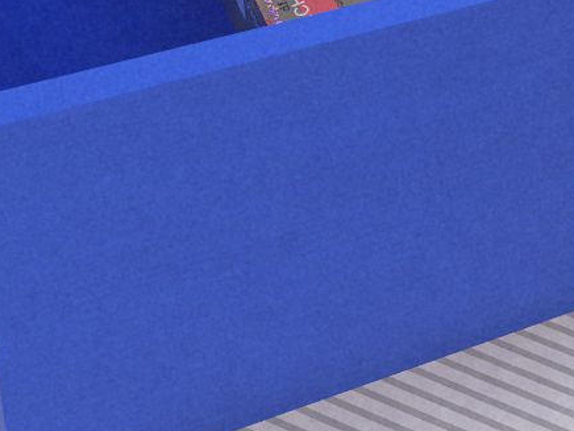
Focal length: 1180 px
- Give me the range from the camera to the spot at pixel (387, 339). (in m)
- approximately 0.443 meters
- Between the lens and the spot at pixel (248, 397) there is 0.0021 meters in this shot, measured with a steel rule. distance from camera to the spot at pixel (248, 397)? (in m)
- About 0.433 meters, going by the photo. Is 0.0021 meters a typo?
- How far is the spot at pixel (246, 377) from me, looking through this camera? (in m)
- approximately 0.417 meters
